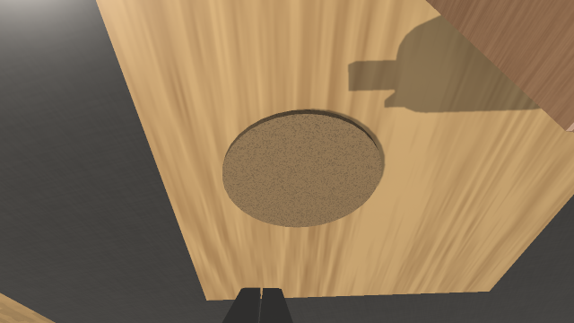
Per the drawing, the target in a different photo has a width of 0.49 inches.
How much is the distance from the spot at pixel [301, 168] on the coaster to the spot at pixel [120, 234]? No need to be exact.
6 inches.
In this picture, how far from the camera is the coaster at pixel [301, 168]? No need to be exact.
8 inches.
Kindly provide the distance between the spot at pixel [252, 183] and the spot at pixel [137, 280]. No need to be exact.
6 inches.
